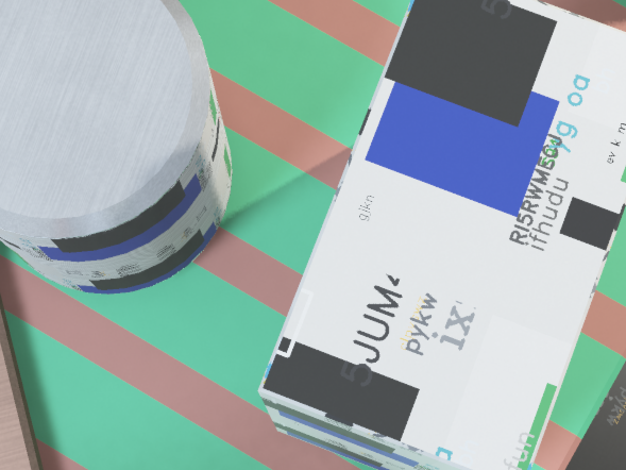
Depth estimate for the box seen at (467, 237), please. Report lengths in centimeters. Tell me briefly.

Somewhere near 37.3cm.

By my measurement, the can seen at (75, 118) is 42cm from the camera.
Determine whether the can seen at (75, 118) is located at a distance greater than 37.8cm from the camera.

yes

